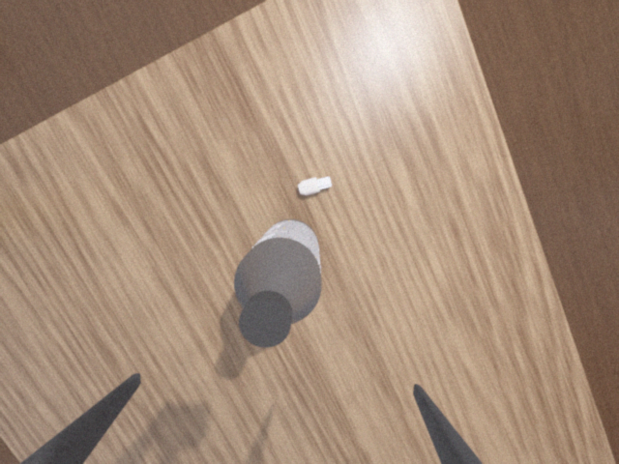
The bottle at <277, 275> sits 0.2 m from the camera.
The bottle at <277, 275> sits 0.2 m from the camera.
